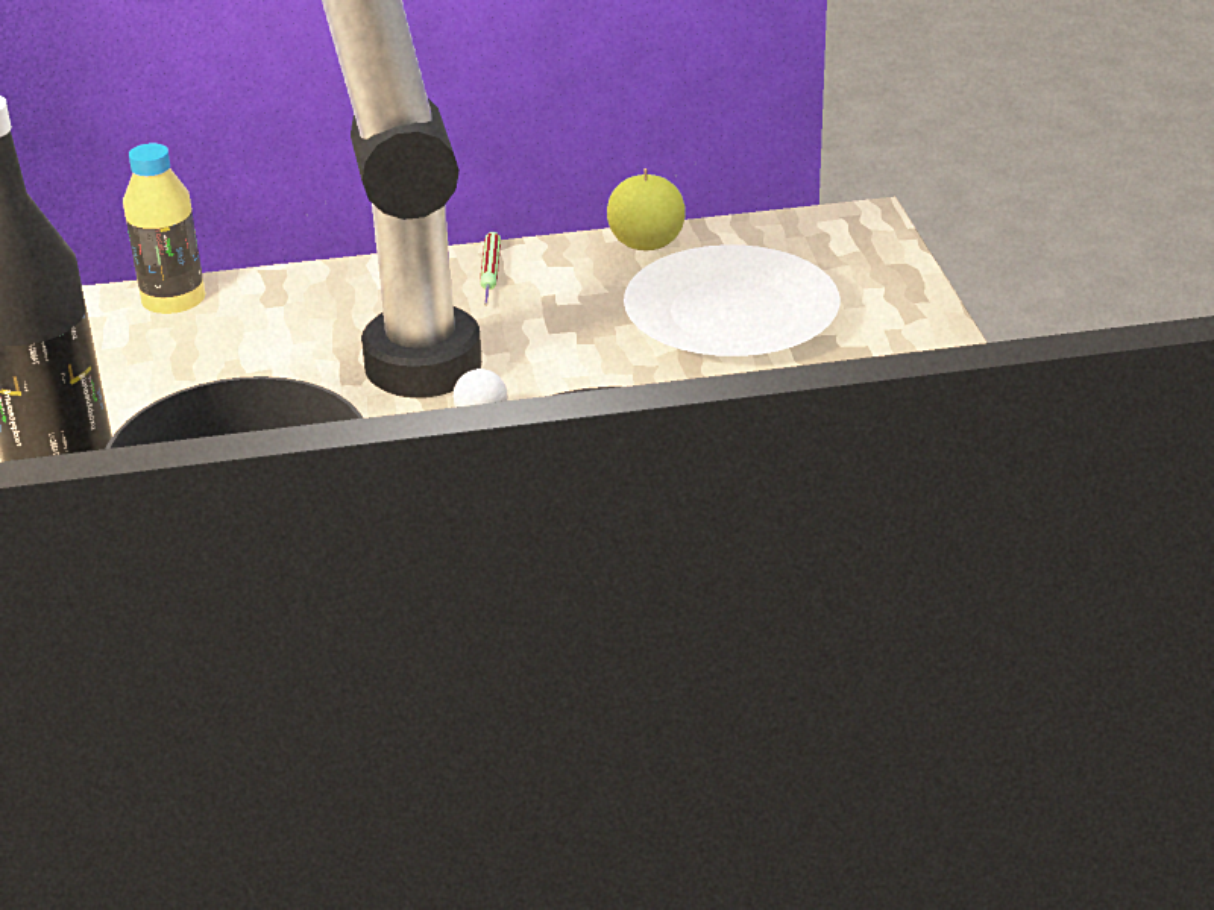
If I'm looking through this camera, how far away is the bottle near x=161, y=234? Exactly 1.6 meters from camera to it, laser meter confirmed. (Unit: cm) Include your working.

Distance ≈ 160.0 cm (as stated)
No estimate is needed, so the answer is 160.0 cm.
